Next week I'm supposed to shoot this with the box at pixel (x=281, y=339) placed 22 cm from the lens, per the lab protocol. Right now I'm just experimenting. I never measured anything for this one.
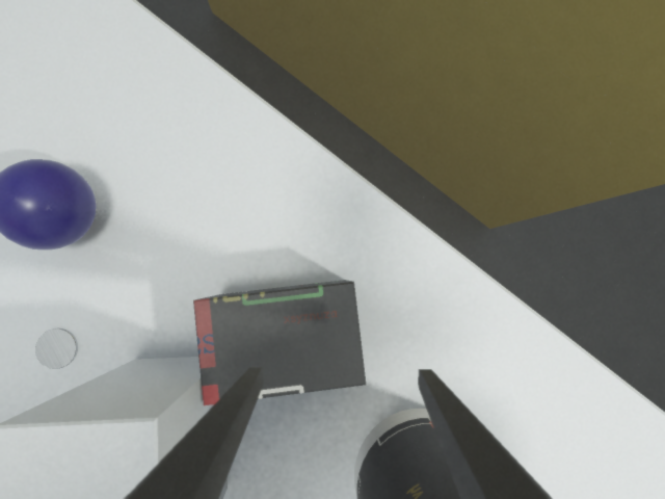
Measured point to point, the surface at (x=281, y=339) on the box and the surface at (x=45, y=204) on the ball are 11.8 cm apart.
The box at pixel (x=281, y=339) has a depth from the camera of 17.3 cm.
